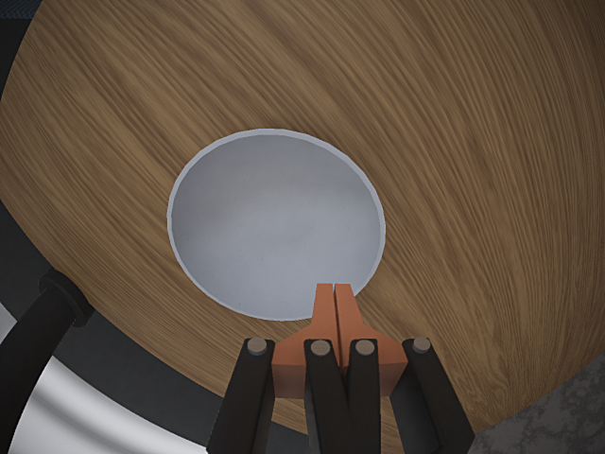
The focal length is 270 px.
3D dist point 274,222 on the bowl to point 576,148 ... 28 centimeters
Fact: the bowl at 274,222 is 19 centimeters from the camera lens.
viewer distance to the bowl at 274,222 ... 19 centimeters
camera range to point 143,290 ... 24 centimeters
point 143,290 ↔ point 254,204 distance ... 16 centimeters
